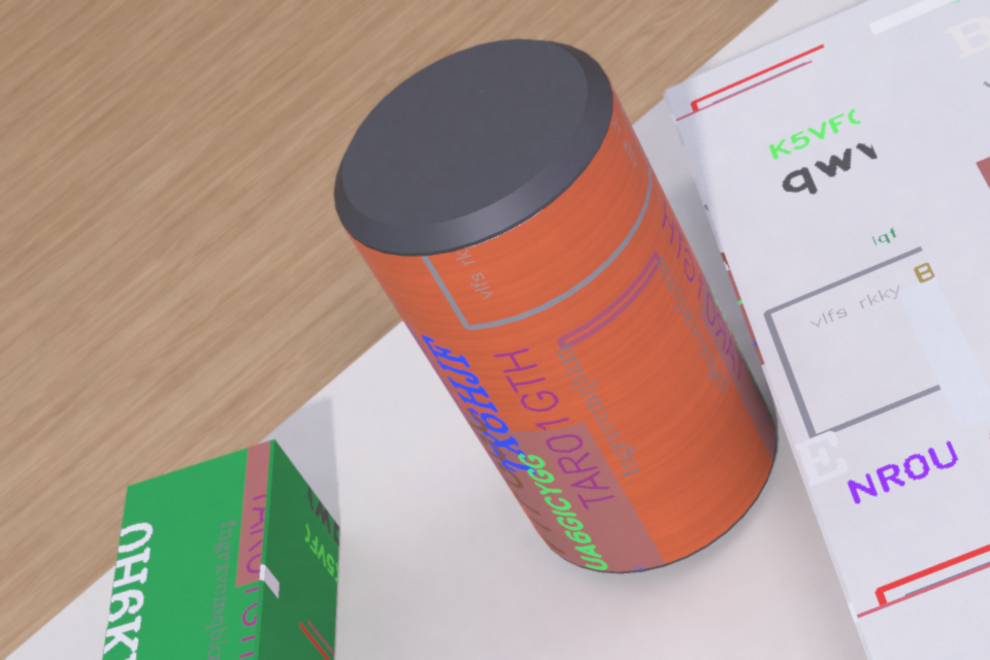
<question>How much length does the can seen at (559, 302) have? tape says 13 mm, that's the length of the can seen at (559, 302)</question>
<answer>I think there's been a mix-up: it looks like 13 cm, not 13 mm.</answer>
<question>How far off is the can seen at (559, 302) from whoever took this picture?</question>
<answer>About 44 cm from the camera.</answer>
